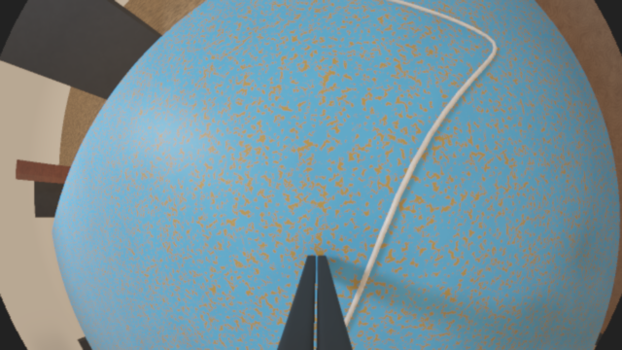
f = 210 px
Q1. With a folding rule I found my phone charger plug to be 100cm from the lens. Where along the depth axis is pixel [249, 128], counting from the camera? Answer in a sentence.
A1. The depth is 15.5cm.

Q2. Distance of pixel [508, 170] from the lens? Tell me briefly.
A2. 11cm or so.

